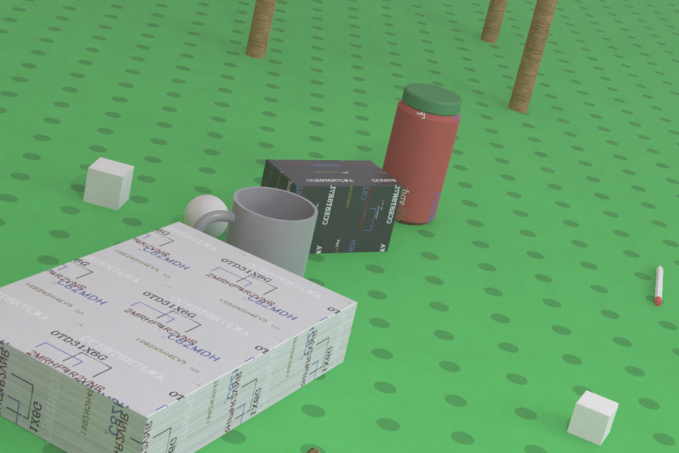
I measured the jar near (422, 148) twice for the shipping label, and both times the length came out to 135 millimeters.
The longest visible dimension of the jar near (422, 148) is 135 millimeters.
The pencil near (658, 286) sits 1342 millimeters from the camera.
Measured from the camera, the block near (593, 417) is 1033 millimeters away.
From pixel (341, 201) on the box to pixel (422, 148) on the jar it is 128 millimeters.
